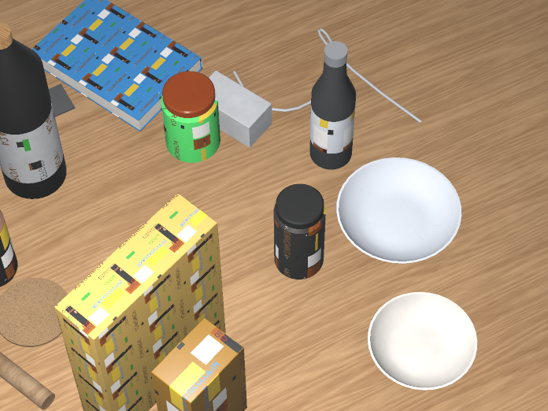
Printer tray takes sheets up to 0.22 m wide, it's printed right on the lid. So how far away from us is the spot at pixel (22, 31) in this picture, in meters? ~2.15 m
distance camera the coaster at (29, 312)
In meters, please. ~1.89 m
